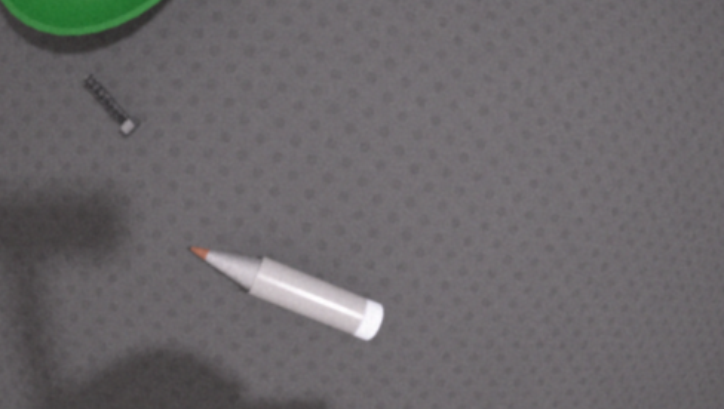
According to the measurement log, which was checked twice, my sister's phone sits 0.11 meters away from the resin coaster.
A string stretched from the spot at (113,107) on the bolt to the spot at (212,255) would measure 0.083 meters.
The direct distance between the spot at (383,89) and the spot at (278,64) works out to 0.049 meters.
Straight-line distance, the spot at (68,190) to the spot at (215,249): 0.08 meters.
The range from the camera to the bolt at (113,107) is 0.196 meters.
